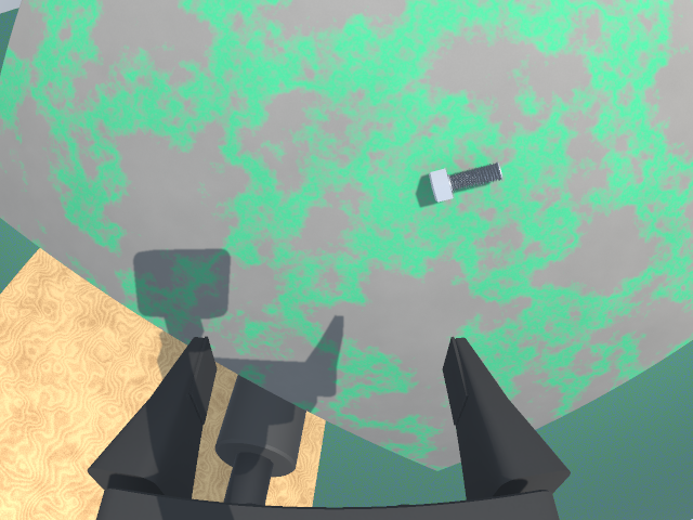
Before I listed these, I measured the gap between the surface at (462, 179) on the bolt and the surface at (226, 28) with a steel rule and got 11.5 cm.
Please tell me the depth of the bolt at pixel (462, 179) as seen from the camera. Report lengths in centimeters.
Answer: 17.5 centimeters
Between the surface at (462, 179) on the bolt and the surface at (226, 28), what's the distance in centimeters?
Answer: 11.5 centimeters
